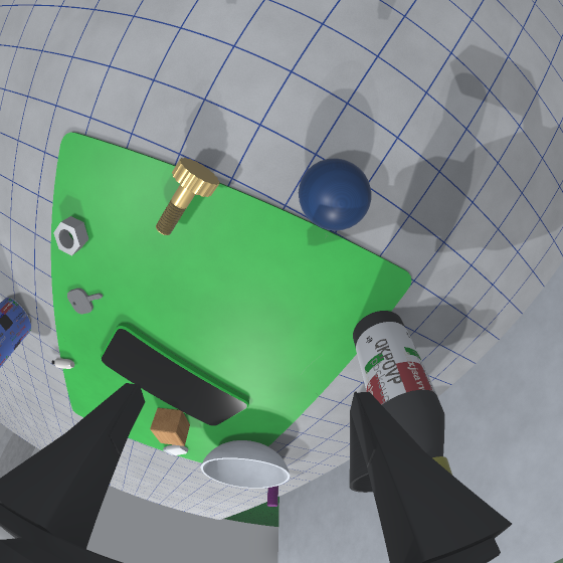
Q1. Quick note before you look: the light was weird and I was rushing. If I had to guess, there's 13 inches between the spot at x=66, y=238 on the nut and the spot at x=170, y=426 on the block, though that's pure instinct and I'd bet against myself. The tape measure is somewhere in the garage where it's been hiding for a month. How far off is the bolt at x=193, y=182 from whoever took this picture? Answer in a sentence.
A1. It's roughly 5.8 inches from the lens.

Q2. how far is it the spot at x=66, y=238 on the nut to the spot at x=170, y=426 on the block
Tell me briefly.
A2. Looks like 9 inches.

